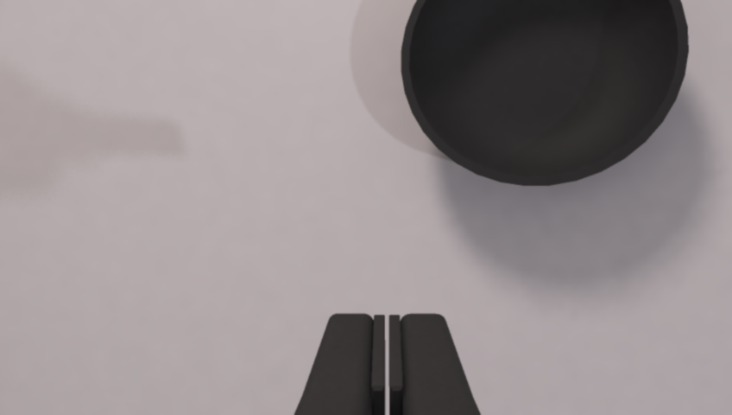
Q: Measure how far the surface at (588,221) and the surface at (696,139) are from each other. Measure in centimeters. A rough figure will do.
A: roughly 5 cm
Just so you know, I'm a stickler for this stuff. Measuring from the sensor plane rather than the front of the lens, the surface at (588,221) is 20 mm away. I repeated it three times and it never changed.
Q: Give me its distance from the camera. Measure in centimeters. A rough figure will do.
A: 20 mm can't be right. It looks like about 20 cm.
